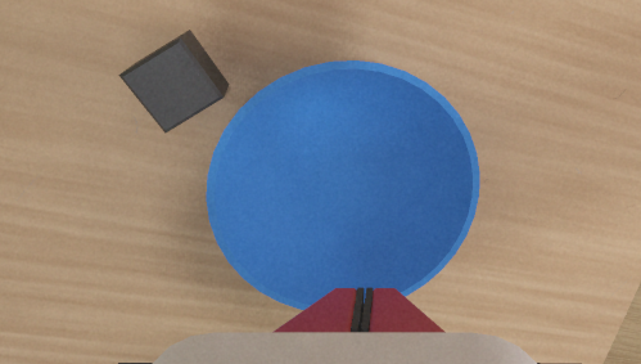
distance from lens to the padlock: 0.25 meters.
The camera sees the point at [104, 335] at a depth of 0.266 meters.
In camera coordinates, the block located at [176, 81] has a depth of 0.201 meters.
